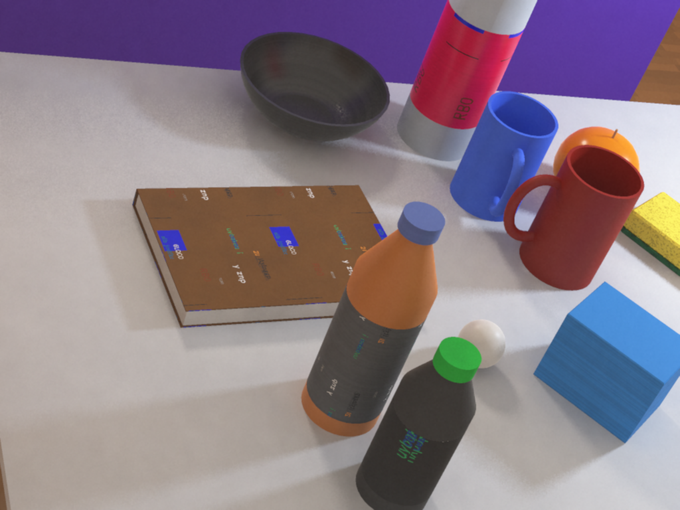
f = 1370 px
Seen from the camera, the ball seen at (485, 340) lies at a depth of 110 cm.
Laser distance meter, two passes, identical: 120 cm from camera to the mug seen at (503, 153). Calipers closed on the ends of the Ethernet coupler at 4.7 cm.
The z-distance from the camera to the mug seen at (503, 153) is 120 cm.
